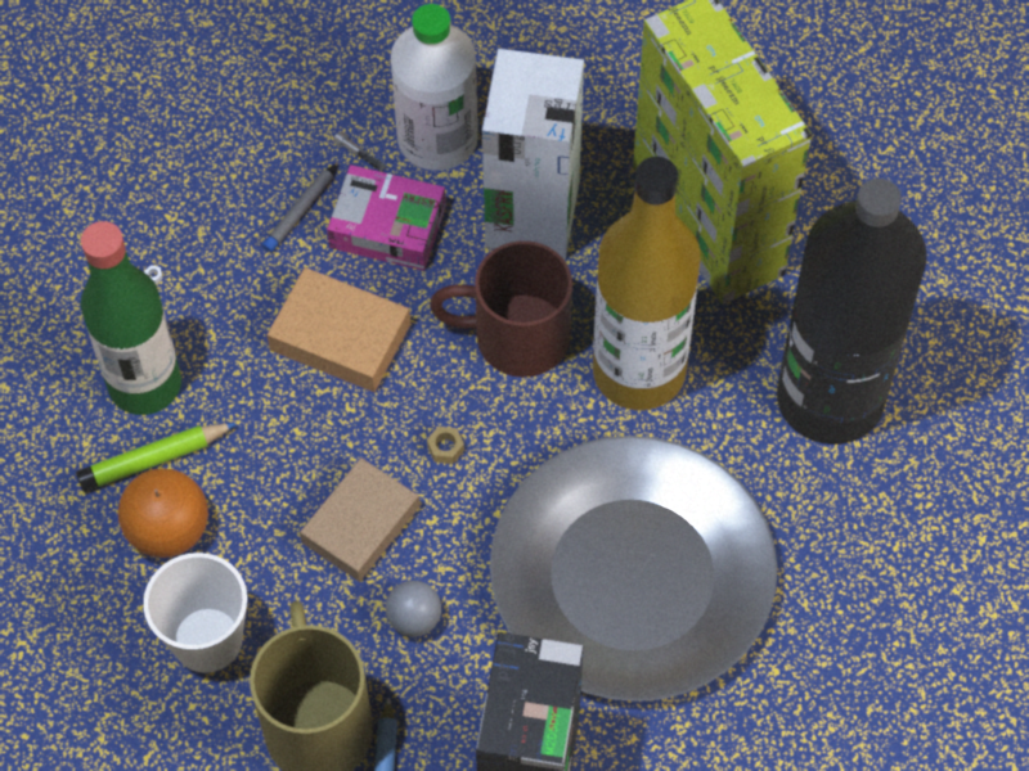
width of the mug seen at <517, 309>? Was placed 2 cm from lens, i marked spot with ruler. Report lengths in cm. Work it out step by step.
2 cm can't be right, so I'll go by the picture.
Distance from the camera ≈ 200.4 cm
Edges: (477, 268), (567, 347)
Apparent size = √((567 - 477)² + (347 - 268)²) = 120 px
Focal length ≈ 2510 px
Actual size = distance from the camera · apparent size / focal length = 200.4 · 120 / 2510 = 9.6 cm
